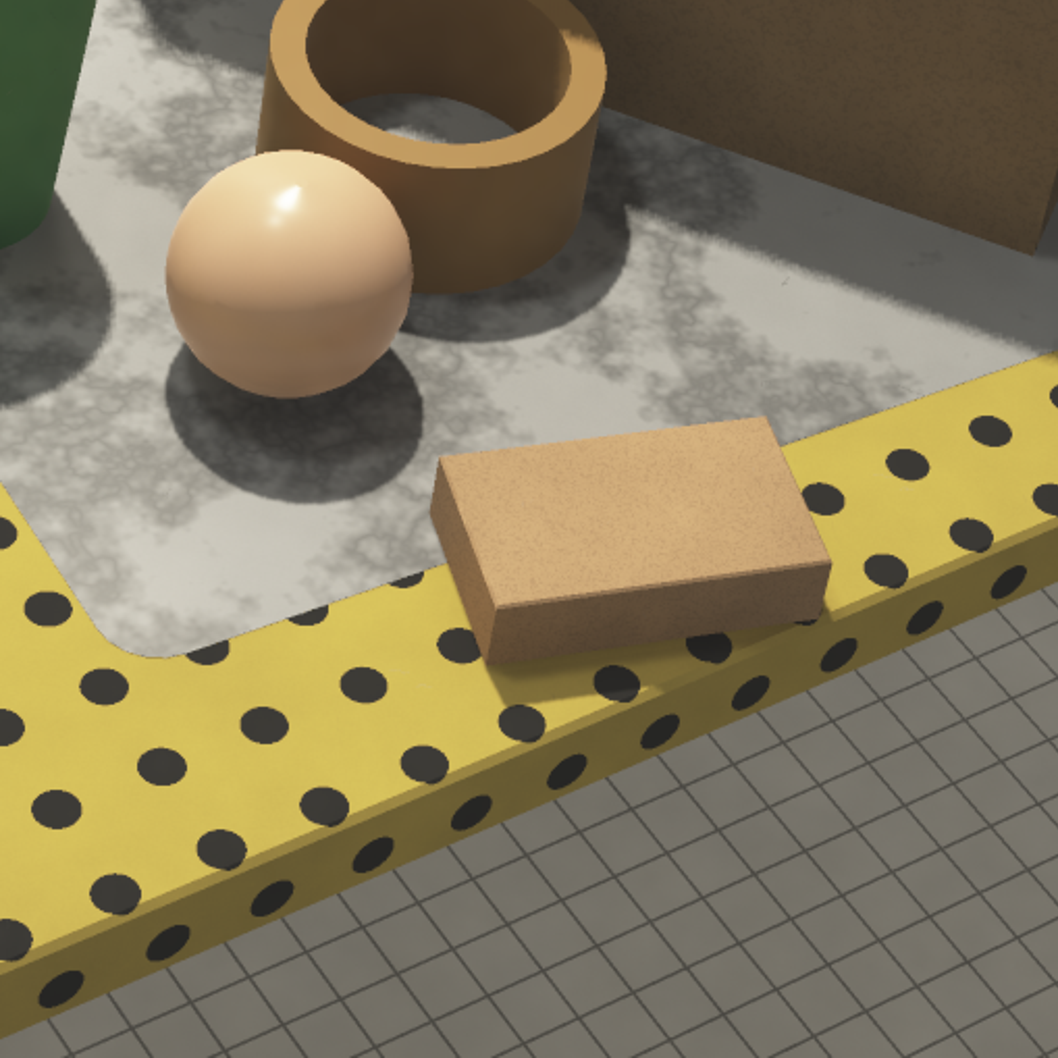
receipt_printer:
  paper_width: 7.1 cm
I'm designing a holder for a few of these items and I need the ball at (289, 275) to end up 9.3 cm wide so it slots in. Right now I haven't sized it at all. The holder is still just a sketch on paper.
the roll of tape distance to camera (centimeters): 133
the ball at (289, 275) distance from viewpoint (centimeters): 119
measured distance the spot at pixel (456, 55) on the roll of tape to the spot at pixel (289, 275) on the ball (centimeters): 15.5
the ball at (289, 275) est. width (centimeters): 6.6
